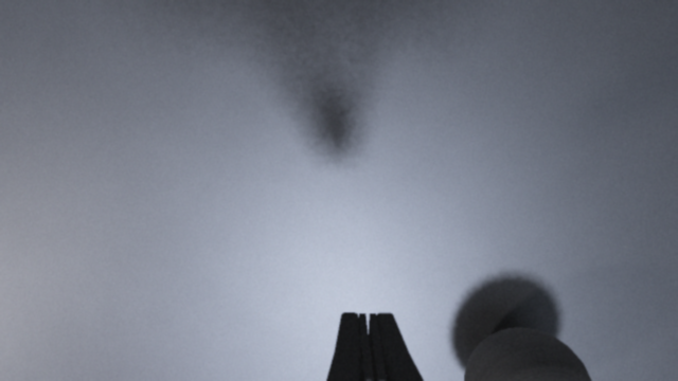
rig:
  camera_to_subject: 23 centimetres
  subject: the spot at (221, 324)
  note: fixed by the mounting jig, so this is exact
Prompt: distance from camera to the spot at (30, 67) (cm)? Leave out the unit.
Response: 19.6

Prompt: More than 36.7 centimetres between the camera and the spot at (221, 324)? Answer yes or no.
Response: No

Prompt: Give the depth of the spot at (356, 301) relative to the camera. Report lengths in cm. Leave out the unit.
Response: 23

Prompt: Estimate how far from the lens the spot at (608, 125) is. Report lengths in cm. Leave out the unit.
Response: 21.3

